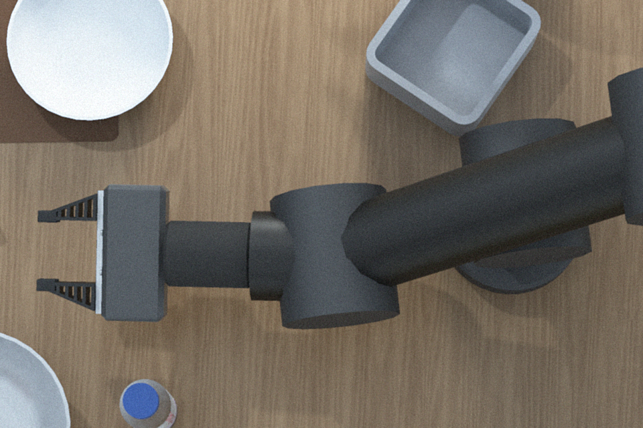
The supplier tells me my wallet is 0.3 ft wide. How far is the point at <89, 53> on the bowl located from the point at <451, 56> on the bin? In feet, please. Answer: 1.1 ft
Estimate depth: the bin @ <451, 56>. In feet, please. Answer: 6 ft
